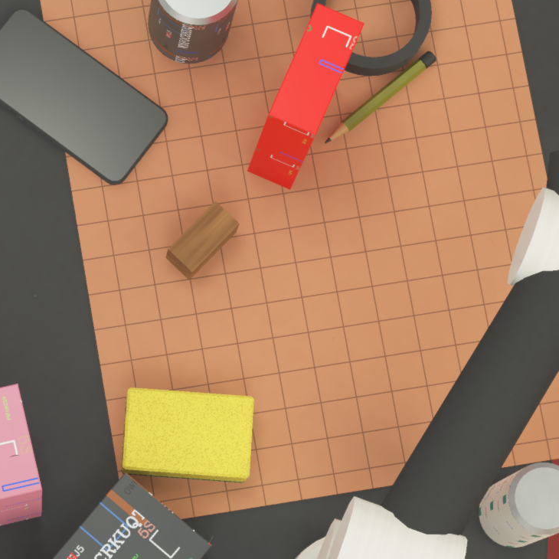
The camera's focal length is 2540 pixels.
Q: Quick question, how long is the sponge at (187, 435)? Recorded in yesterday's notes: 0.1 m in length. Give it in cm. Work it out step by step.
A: Physical size = 10.0 cm (your figure)
No estimate is needed, so the answer is 10.0 cm.
